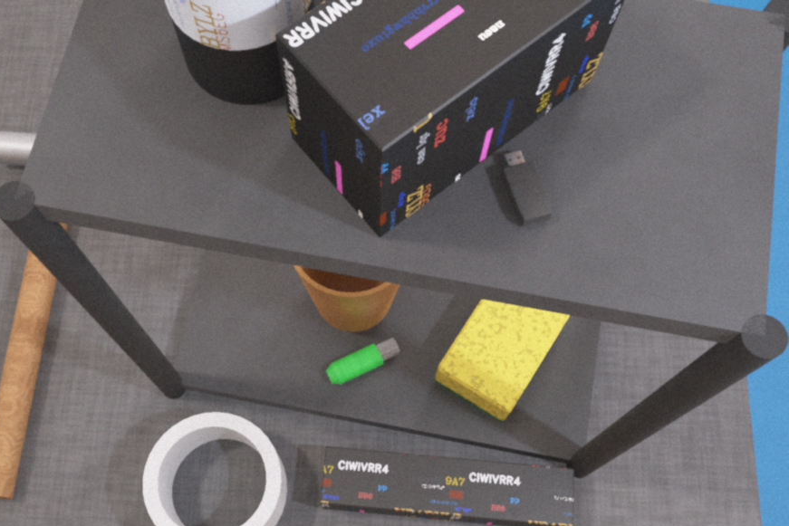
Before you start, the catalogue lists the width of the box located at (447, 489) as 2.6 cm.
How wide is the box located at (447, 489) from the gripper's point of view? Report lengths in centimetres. 2.6
